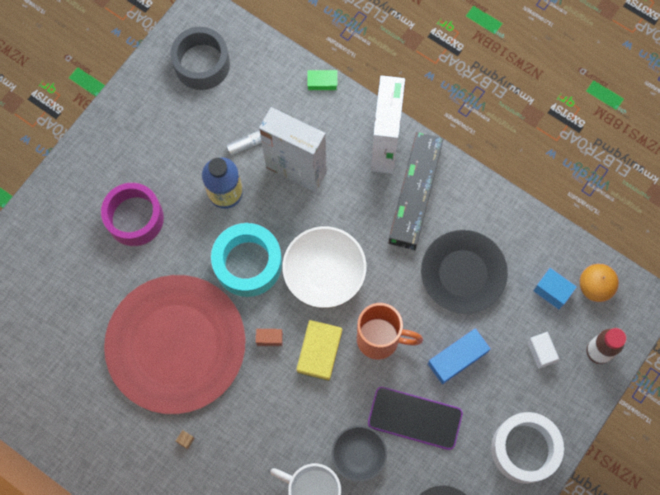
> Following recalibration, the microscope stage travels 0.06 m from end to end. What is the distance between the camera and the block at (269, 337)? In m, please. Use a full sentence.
The camera is separated from the block at (269, 337) by 1.76 m.
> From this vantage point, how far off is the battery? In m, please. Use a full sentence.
The distance from the camera to the battery is 1.86 m.
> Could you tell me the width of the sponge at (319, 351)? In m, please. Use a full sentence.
The sponge at (319, 351) measures 0.05 m across.
